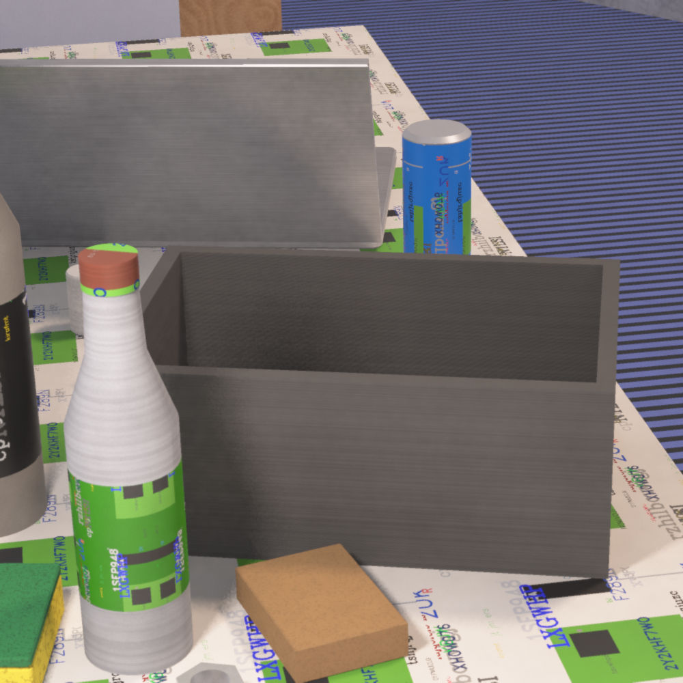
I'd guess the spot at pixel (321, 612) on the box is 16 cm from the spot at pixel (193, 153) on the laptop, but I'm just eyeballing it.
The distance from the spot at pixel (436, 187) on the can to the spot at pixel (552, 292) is 23.1 cm.
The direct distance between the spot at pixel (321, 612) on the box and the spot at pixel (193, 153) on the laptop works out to 56.3 cm.
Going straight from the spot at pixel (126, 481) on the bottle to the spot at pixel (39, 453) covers 21.3 cm.
